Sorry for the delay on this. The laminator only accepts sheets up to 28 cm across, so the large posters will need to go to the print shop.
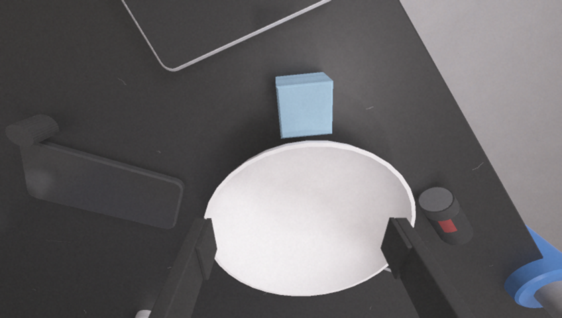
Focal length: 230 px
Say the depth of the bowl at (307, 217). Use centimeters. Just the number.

25.8

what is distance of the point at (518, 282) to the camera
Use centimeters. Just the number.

31.7

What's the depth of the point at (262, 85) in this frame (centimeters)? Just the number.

19

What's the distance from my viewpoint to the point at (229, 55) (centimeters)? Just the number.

17.8

